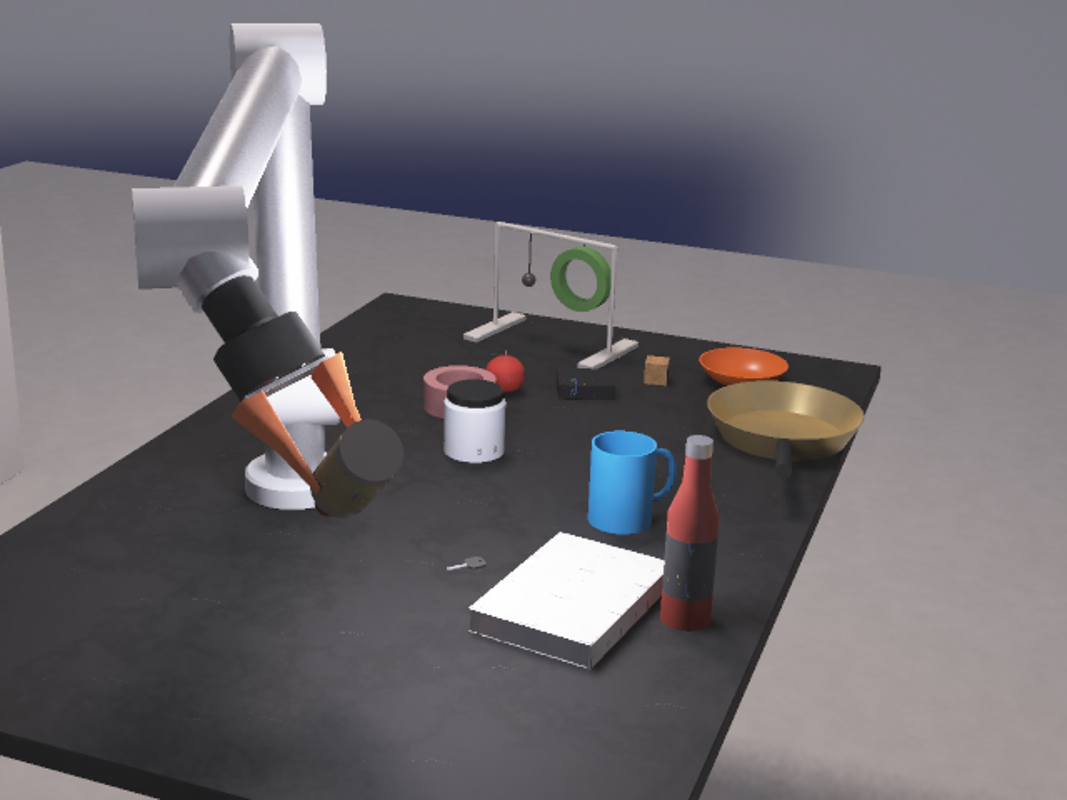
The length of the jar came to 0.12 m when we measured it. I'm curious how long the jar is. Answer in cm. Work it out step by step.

True size ≈ 12.0 cm (given)
There's nothing to calculate: the length is 12.0 cm.
